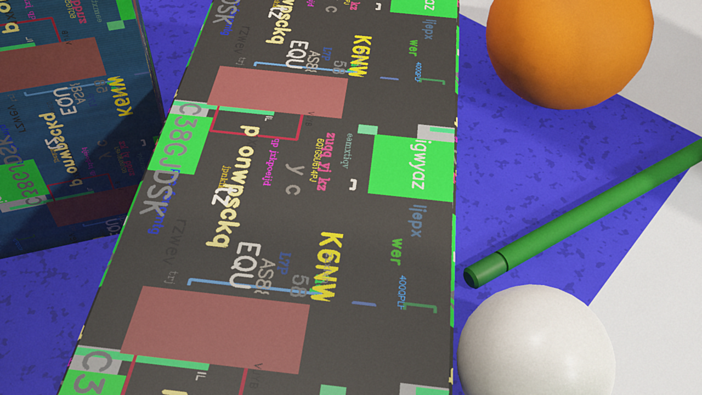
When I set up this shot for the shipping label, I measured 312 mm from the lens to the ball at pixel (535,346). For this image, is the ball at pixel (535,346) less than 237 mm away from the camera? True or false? False
